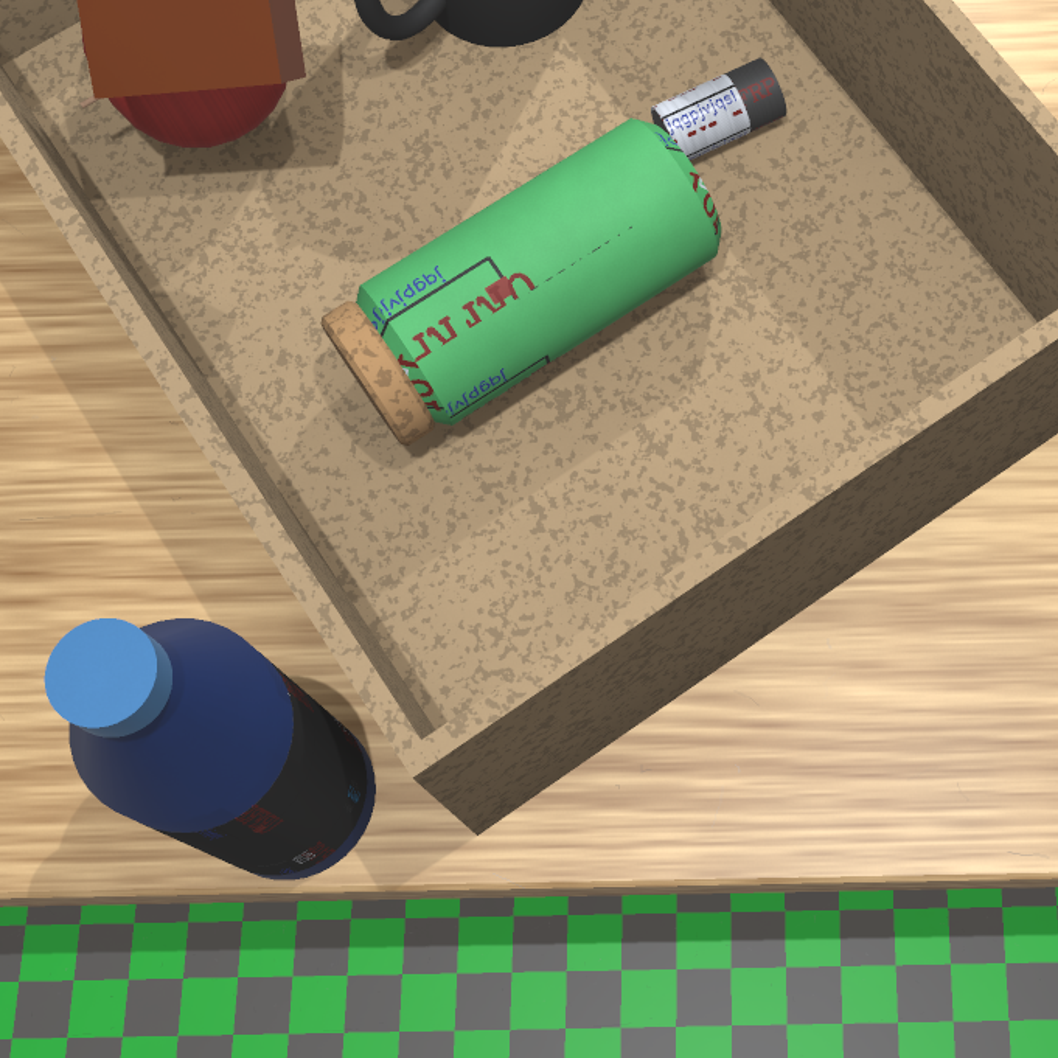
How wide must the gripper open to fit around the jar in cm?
Around 6.2 centimeters
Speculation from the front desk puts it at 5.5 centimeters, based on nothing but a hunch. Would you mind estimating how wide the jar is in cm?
Around 6.2 centimeters
